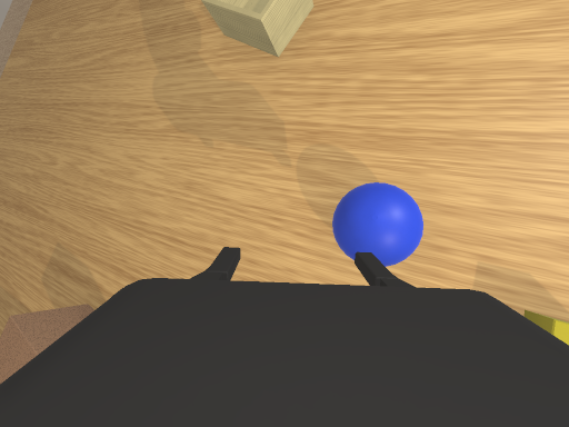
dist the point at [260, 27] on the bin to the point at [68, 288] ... 18 in
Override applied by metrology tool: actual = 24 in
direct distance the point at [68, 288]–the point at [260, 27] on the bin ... 24 in
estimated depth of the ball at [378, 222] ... 8 in
